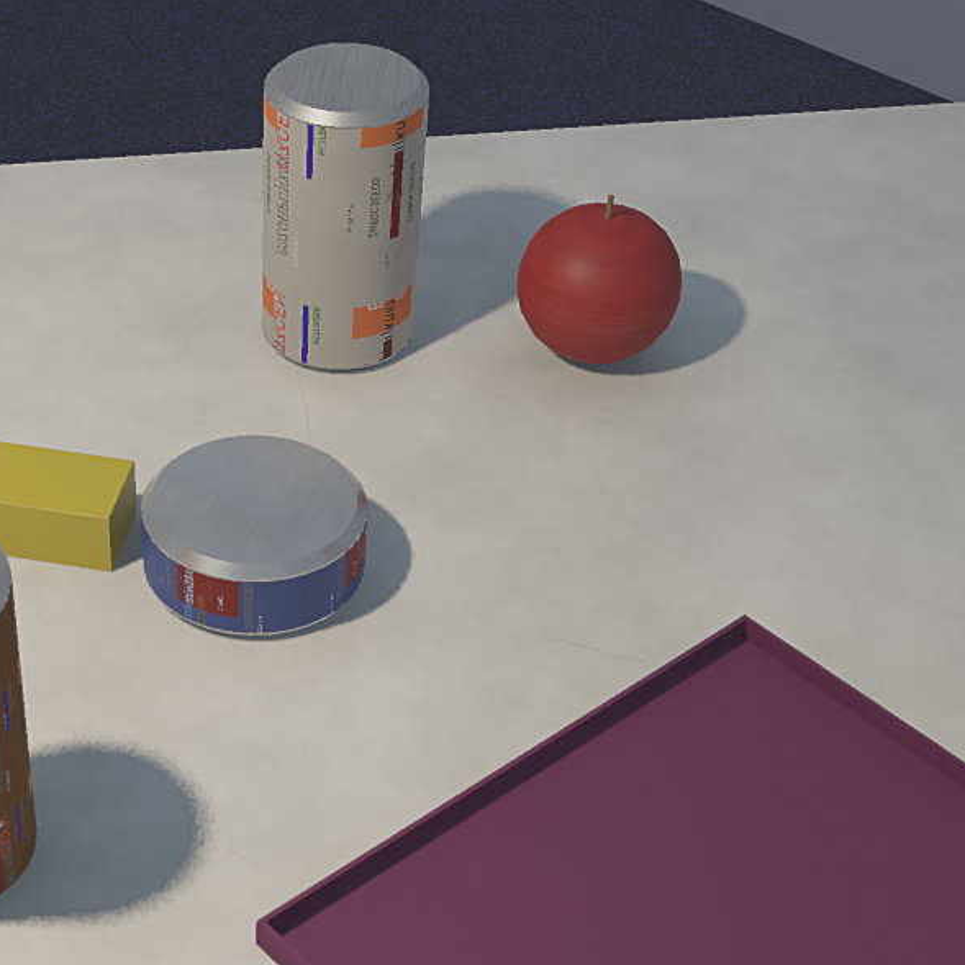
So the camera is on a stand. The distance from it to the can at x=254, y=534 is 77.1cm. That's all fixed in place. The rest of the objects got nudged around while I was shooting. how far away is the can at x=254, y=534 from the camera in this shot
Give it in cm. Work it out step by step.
Distance: about 77.1 cm (from the question)
Answer: 77.1 cm
